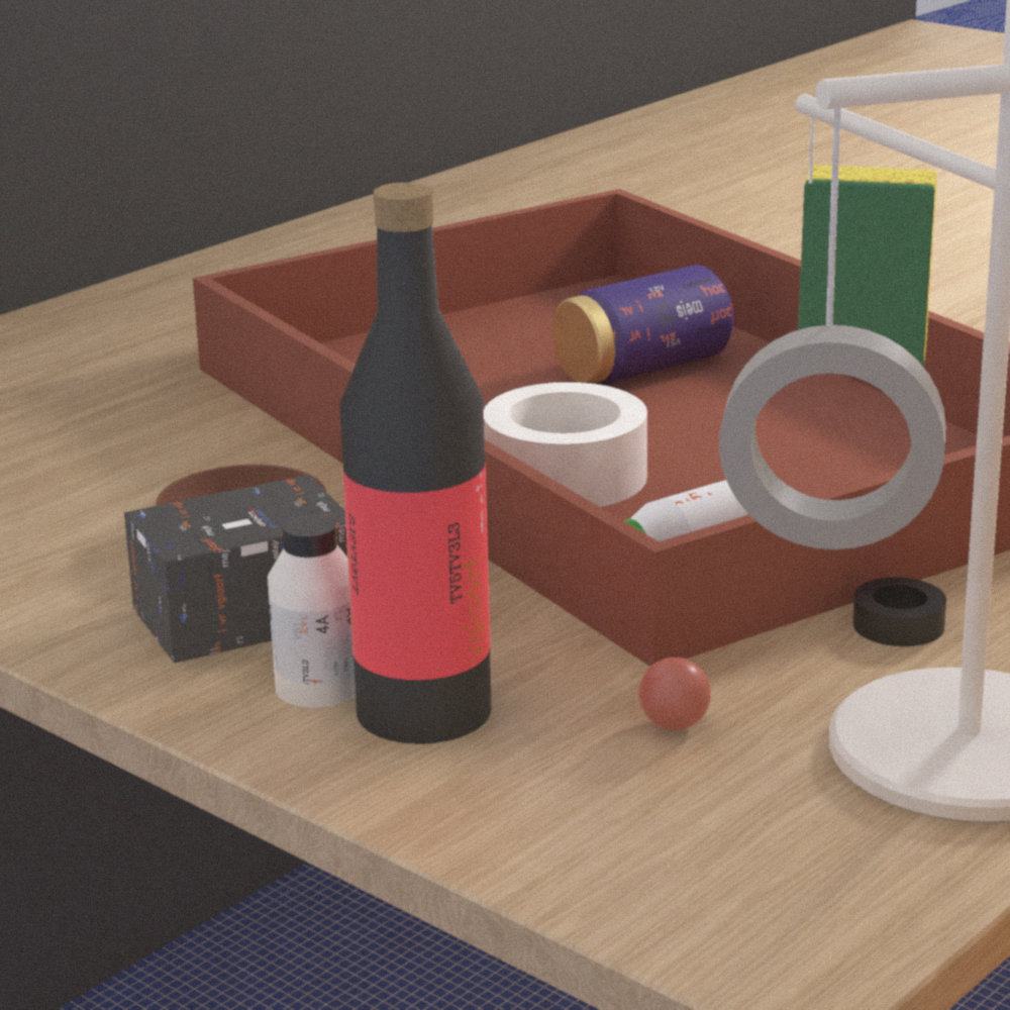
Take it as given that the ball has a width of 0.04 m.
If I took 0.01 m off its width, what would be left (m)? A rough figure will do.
0.03 m.
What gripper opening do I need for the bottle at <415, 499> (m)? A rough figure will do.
0.08 m.
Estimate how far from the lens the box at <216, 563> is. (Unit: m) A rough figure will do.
1.38 m.
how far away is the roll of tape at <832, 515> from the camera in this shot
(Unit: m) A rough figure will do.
1.15 m.
